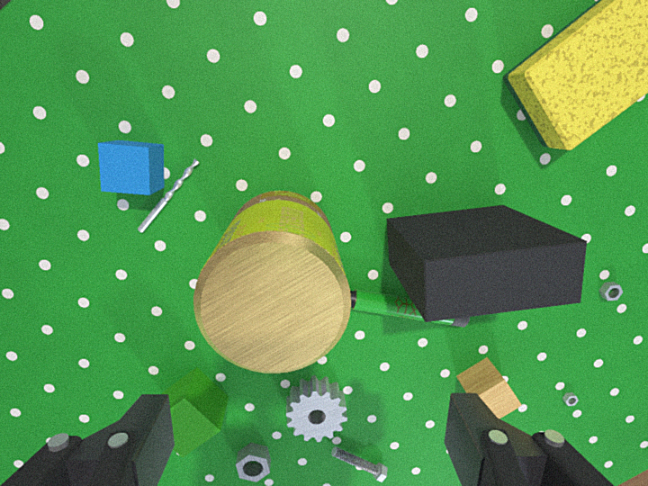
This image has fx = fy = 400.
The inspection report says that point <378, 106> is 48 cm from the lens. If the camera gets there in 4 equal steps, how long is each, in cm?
12
